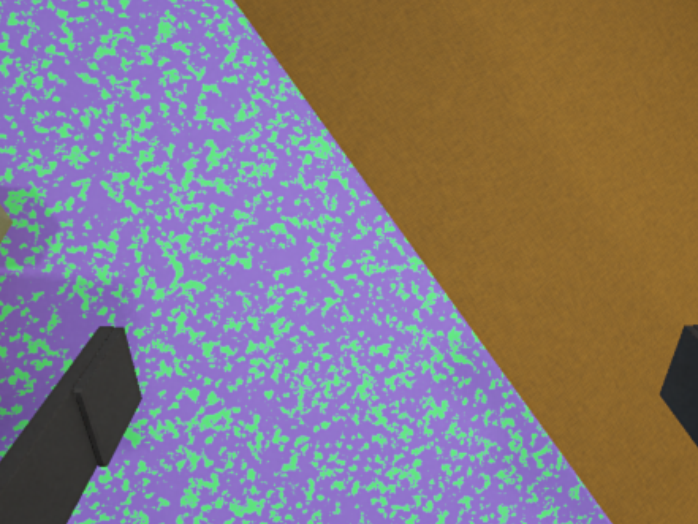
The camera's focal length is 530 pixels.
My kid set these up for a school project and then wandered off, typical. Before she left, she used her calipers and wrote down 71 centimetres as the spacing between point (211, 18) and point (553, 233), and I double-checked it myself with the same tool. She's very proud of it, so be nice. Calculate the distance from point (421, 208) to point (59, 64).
61.2 centimetres
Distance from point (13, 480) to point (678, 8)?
109.9 centimetres
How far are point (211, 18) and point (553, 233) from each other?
71 centimetres
